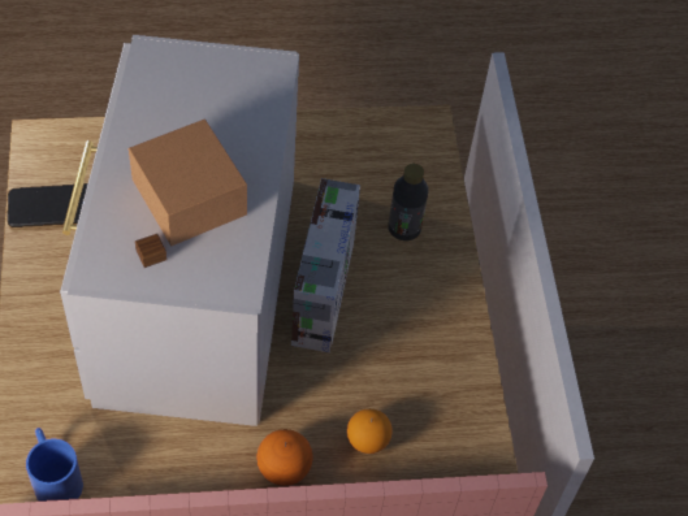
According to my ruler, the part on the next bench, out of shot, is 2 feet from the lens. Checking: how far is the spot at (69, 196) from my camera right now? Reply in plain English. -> Roughly 6.7 feet from the viewpoint.
